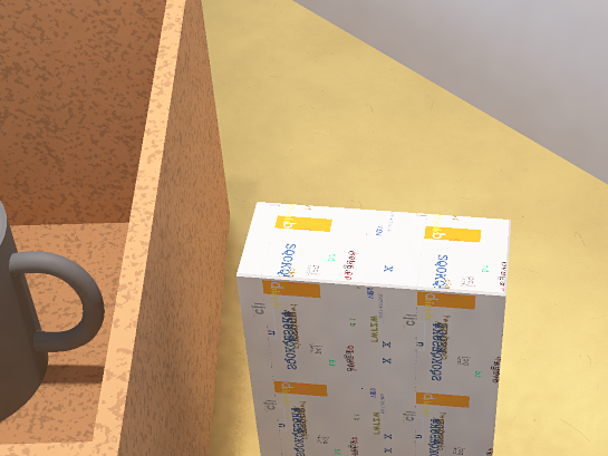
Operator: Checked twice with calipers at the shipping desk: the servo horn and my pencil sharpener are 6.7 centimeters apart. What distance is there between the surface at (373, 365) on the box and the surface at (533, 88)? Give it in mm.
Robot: ~506 millimetres
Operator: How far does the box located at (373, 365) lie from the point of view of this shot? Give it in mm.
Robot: ~464 millimetres
